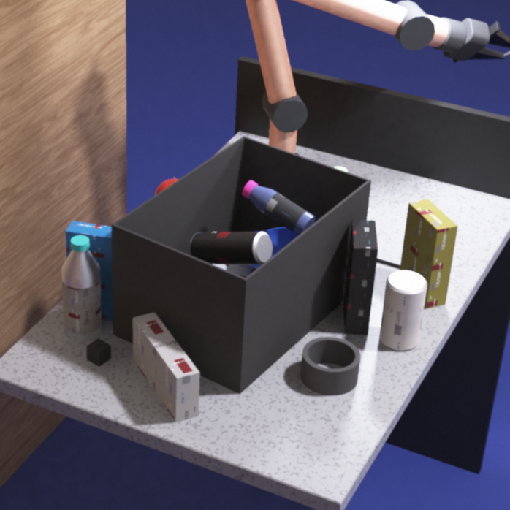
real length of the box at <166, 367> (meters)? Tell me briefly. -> Roughly 0.19 m.
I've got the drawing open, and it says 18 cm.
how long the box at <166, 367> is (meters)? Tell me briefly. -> 0.18 m end to end.
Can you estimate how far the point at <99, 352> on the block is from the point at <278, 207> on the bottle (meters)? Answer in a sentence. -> I get 0.37 m.
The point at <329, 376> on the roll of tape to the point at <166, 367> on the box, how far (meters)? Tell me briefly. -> 0.25 m
